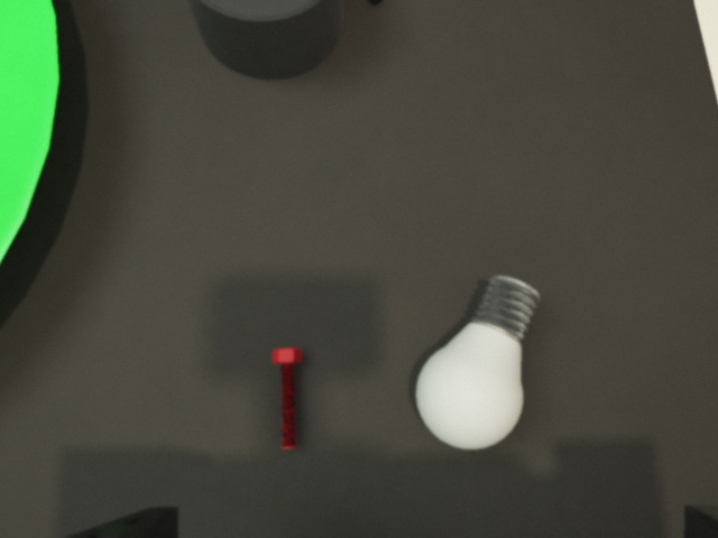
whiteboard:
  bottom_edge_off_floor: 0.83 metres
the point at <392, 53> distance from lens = 0.17 metres
